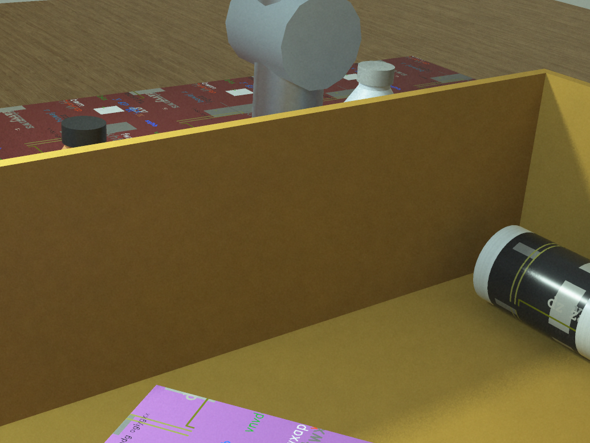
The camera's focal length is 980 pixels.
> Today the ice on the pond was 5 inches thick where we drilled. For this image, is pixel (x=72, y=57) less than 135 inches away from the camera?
No
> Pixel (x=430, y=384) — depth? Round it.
26 inches
